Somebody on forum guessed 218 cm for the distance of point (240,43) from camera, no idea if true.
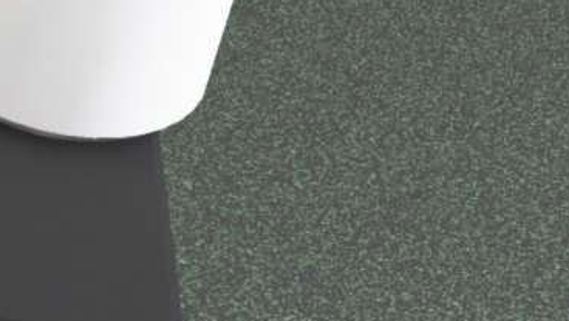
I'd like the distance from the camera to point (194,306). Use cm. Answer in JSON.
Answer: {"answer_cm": 114.7}
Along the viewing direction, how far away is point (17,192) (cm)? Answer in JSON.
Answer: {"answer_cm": 21.3}
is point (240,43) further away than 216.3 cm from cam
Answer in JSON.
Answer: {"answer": false}
